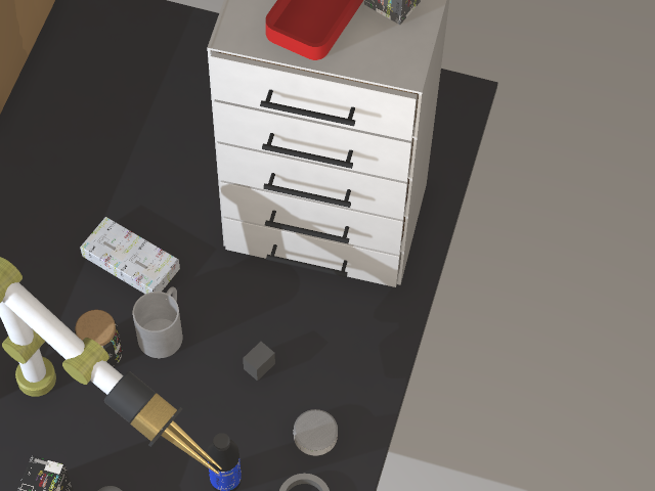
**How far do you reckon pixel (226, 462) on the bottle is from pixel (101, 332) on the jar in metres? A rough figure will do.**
It's about 0.4 meters.

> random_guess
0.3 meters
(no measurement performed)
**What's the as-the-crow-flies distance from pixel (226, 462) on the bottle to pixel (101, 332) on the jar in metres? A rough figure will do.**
Around 0.4 meters, point to point.

